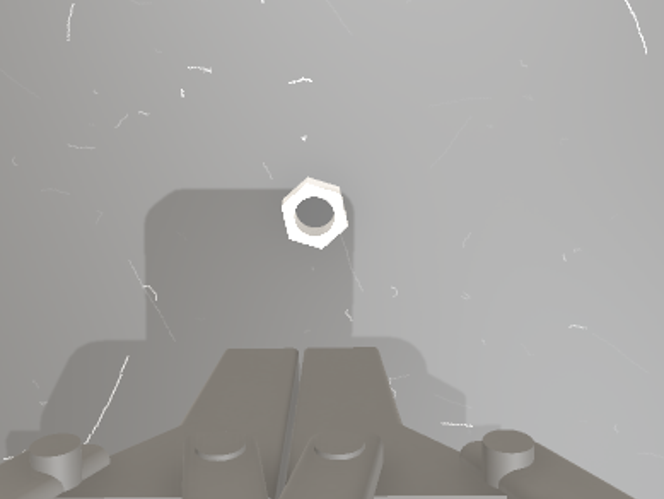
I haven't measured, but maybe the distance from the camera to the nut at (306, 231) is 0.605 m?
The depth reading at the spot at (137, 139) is 0.2 m.
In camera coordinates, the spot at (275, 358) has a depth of 0.113 m.
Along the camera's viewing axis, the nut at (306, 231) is 0.202 m out.
